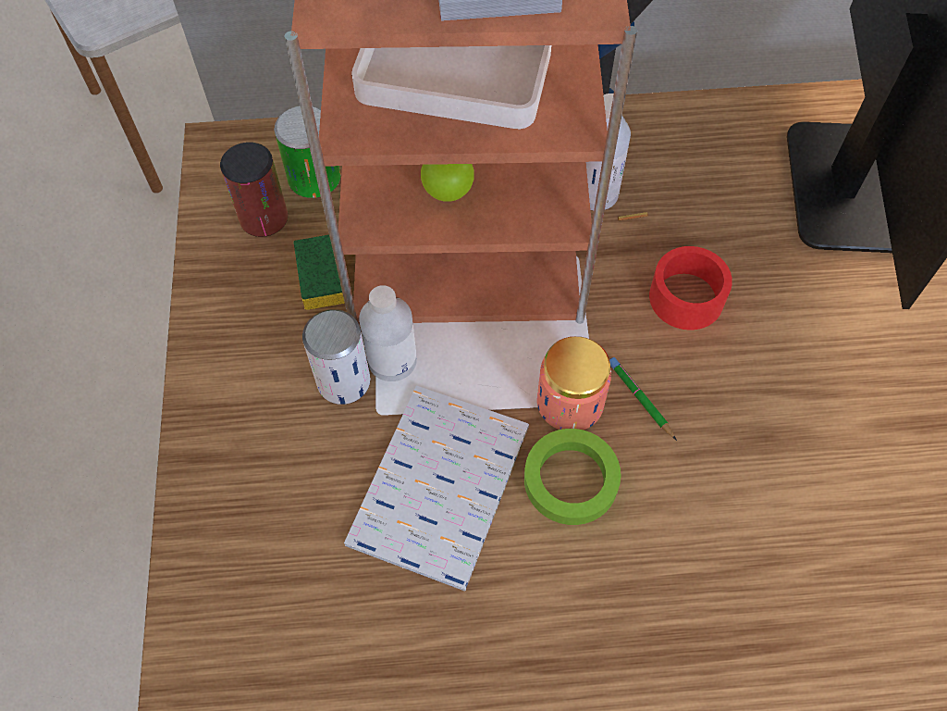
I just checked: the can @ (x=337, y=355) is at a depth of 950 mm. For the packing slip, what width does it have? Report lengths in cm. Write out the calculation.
Depth ≈ 95.0 cm (as stated)
Edges: (310, 364), (364, 349)
Apparent size = sqrt((364 - 310)^2 + (364 - 349)^2) = 56 px
Focal length ≈ 970 px
True size = depth * apparent size / focal length = 95.0 * 56 / 970 = 5.5 cm
